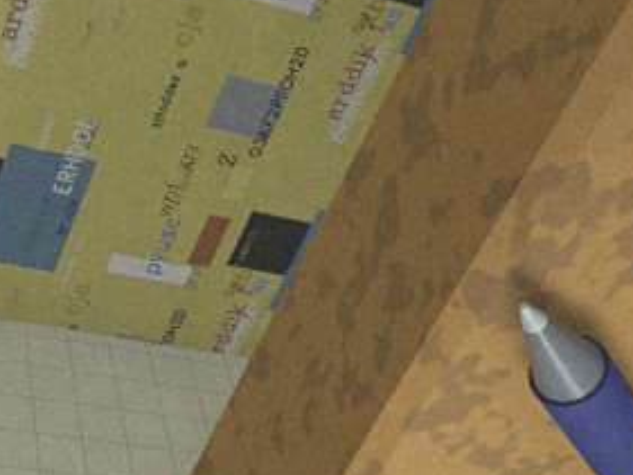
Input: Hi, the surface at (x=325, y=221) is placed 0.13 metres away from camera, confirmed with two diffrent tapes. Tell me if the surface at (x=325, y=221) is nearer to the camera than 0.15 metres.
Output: yes
